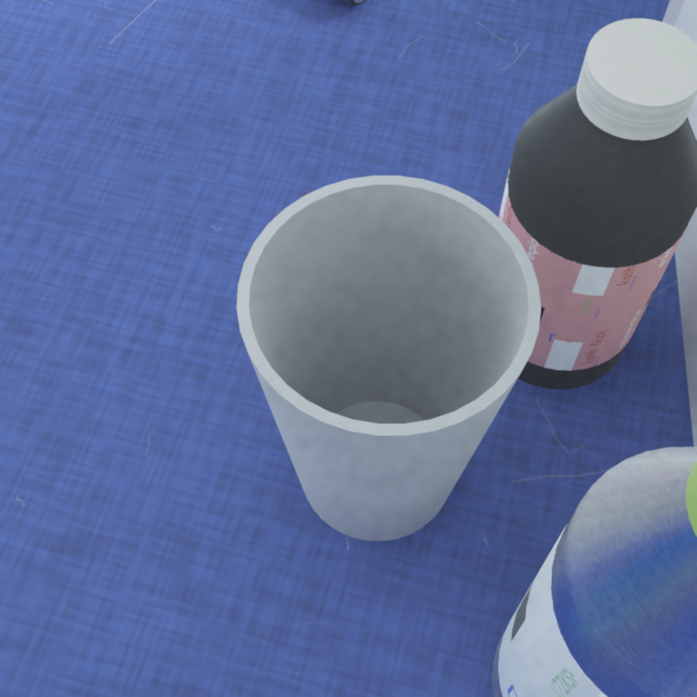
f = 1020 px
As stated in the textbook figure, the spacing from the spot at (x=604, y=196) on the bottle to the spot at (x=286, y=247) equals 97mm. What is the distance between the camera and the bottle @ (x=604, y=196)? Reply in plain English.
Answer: Seen from the camera, the bottle @ (x=604, y=196) lies at a depth of 307mm.
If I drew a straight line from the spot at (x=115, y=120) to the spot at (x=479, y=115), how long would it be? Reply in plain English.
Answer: The spot at (x=115, y=120) and the spot at (x=479, y=115) are 168mm apart.
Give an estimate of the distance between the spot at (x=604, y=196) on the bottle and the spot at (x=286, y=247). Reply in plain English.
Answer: In the real scene, the spot at (x=604, y=196) on the bottle and the spot at (x=286, y=247) are separated by 97mm, point to point.
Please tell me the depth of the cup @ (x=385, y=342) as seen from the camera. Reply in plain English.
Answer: The cup @ (x=385, y=342) sits 364mm from the camera.
